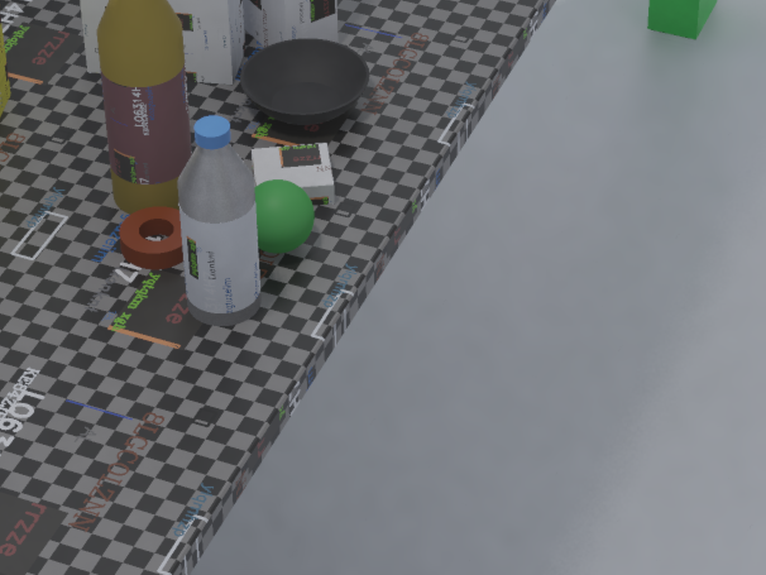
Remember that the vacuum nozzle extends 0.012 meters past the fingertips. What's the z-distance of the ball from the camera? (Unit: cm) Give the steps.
Physical size ≈ 5.2 cm
Opposite edges: (257, 217), (314, 214)
Apparent size = √((314 − 257)² + (217 − 214)²) = 57 px
Focal length ≈ 2530 px
Distance = focal length × physical size / apparent size = 2530 × 5.2 / 57 = 230.8 cm
